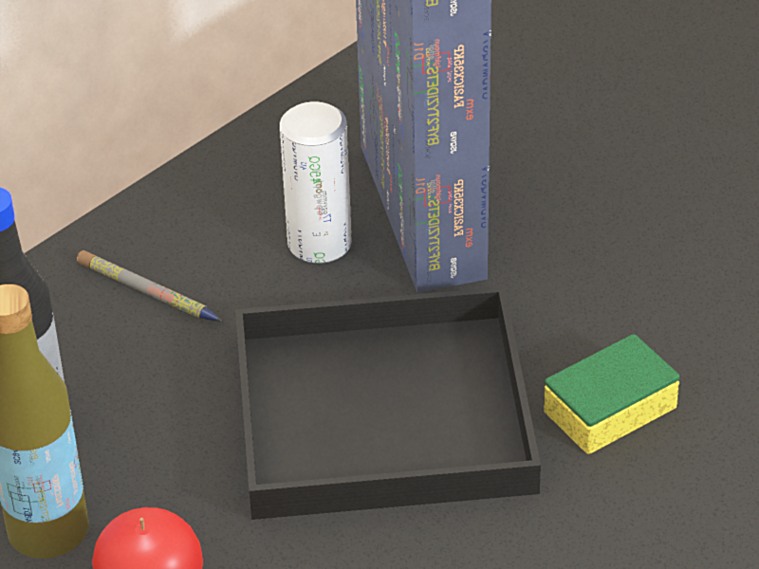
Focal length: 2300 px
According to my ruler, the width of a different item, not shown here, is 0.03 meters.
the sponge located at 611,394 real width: 0.06 meters
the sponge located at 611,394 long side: 0.1 meters
